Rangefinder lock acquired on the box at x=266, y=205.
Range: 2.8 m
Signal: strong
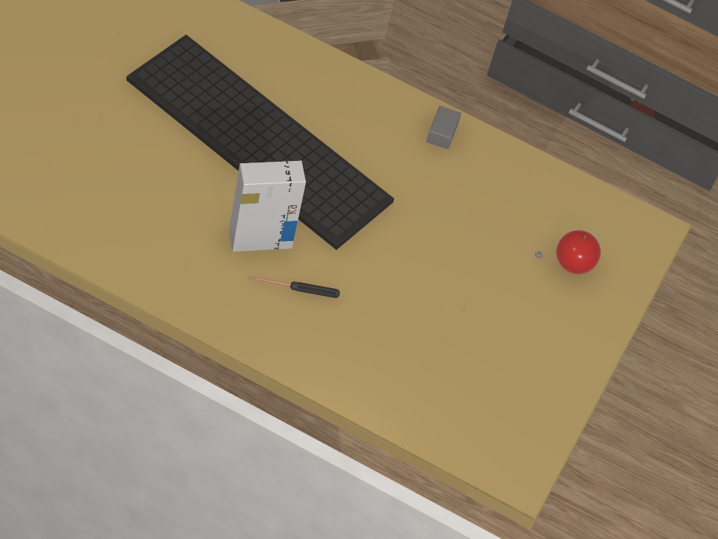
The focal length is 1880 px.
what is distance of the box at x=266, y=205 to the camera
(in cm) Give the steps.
Depth = 280.0 cm (given)
So the depth is 280.0 cm.
